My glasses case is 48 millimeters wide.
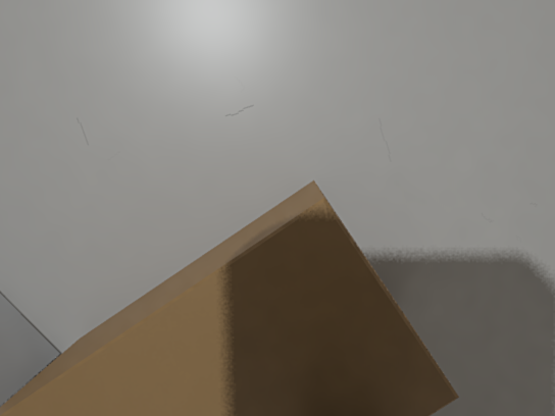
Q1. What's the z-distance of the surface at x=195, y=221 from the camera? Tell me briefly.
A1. That's 141 millimeters.

